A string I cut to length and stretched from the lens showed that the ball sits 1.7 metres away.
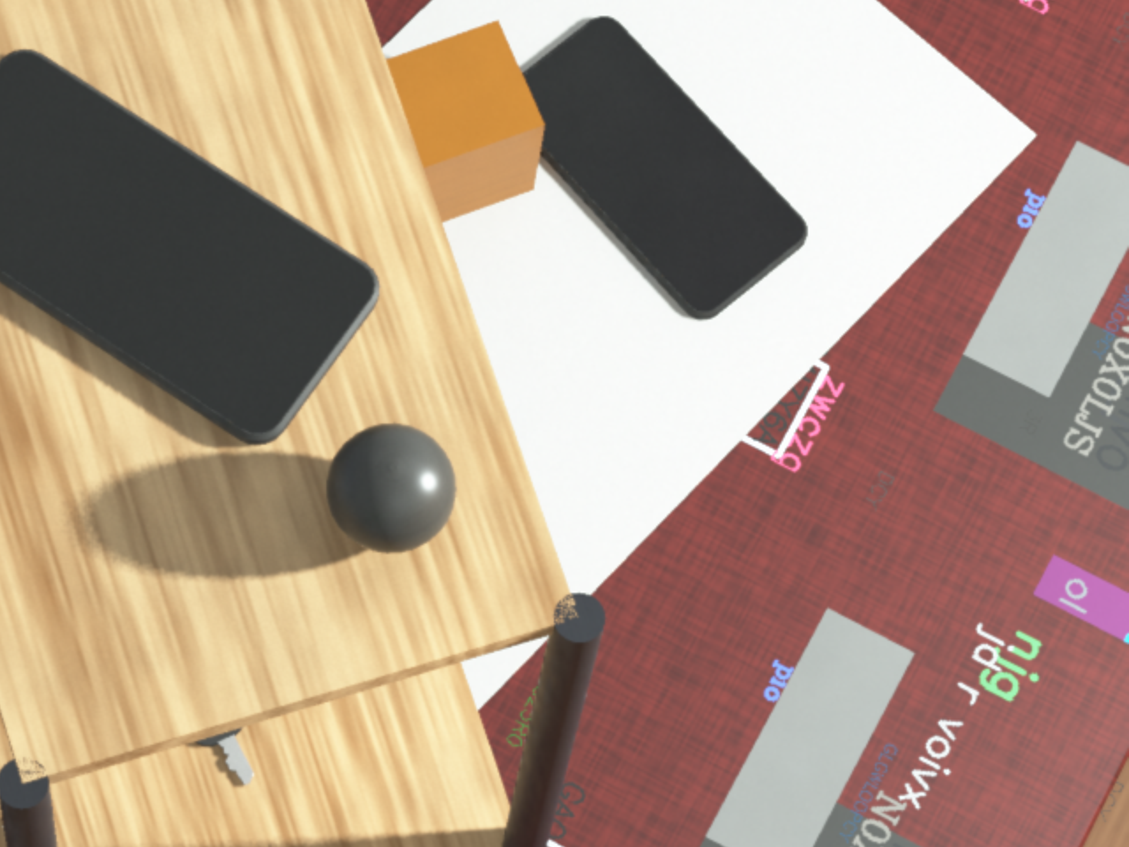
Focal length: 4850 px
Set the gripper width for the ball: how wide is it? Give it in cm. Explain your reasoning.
Distance = 170.0 cm (given)
Edge pixels: (327, 488), (456, 488)
Size in pixels = 456 - 327 = 129 px
Physical size = distance · size in pixels / focal length = 170.0 · 129 / 4850 = 4.5 cm
